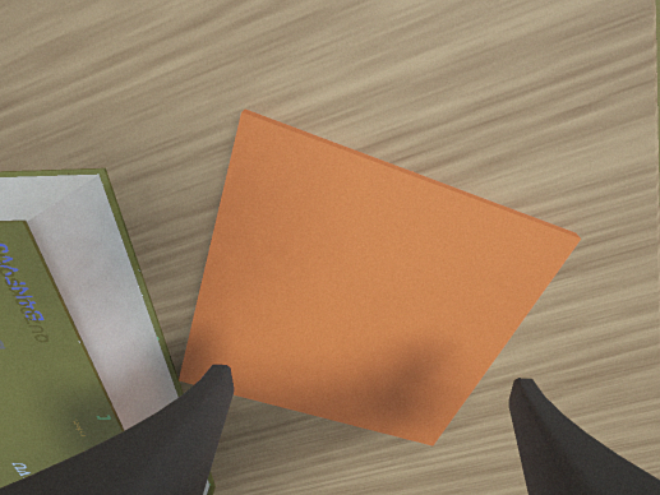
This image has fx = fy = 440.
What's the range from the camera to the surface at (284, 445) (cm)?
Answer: ~18.8 cm
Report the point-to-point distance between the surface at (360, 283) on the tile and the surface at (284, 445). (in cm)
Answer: ~9.2 cm
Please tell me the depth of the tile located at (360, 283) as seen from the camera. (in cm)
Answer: ~14 cm
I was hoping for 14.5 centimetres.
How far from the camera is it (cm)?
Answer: ~14 cm
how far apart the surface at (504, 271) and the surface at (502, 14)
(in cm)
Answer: ~7.1 cm
